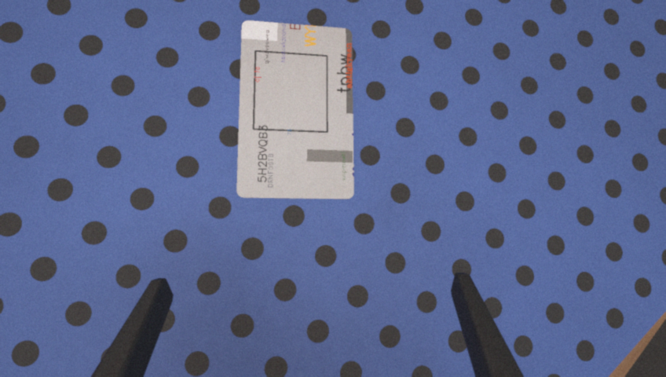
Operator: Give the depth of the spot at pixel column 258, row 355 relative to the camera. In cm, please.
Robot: ~16.9 centimetres.
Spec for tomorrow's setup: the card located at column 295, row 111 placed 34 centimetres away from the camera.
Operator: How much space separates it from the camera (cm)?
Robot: ~18.6 centimetres.
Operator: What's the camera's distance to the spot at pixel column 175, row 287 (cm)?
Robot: ~16.7 centimetres.
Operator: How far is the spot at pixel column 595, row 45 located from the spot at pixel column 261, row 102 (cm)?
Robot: ~18.8 centimetres.
